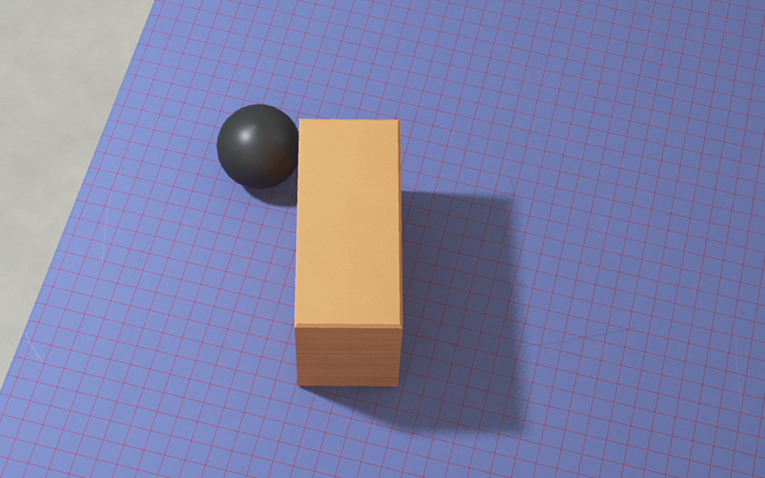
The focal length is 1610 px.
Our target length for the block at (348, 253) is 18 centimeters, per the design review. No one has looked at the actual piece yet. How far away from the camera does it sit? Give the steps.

True size ≈ 13.0 cm
Edge pixels: (348, 385), (350, 119)
Size in the image = √((350 - 348)² + (385 - 119)²) = 266 px
Depth = focal length × true size / size in the image = 1610 × 13.0 / 266 = 78.7 cm
